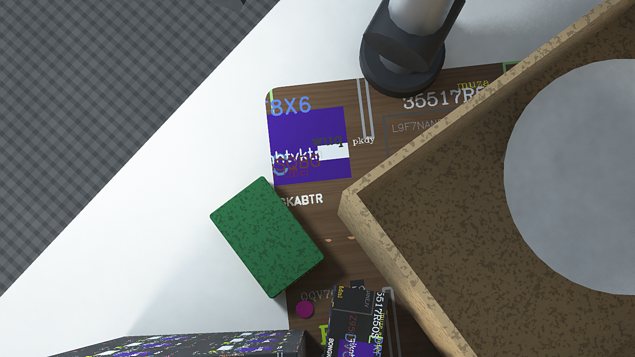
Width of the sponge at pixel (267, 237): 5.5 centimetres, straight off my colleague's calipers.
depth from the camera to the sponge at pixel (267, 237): 66.7 centimetres
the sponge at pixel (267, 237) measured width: 5.5 centimetres
